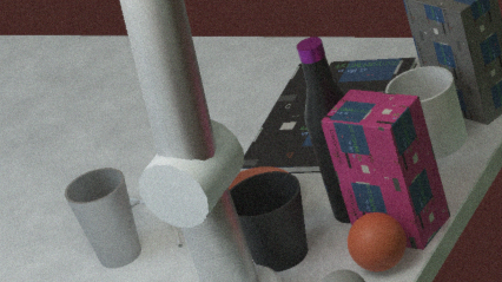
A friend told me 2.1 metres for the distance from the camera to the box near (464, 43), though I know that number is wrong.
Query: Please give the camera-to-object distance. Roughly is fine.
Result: It's about 2.3 metres away.
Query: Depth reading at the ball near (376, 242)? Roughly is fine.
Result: The depth is 2.1 metres.
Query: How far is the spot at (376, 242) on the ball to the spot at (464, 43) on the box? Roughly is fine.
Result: Around 0.3 metres.
